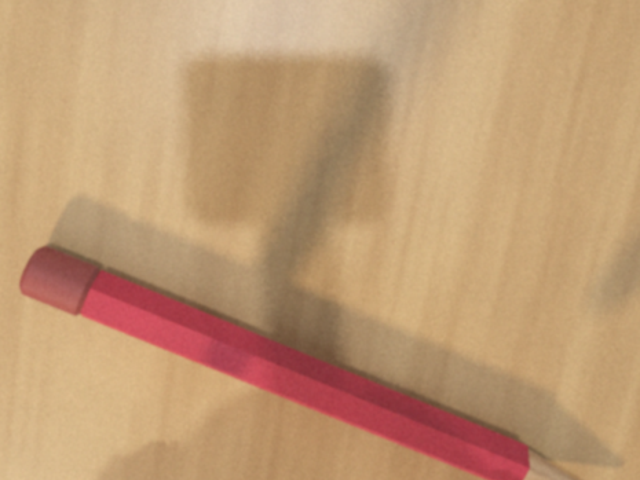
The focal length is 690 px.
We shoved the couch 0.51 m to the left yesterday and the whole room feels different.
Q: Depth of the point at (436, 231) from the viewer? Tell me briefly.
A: The camera is separated from the point at (436, 231) by 0.14 m.
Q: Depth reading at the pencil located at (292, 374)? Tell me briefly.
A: The camera sees the pencil located at (292, 374) at a depth of 0.134 m.
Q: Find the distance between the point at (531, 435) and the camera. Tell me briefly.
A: Measured from the camera, the point at (531, 435) is 0.151 m away.
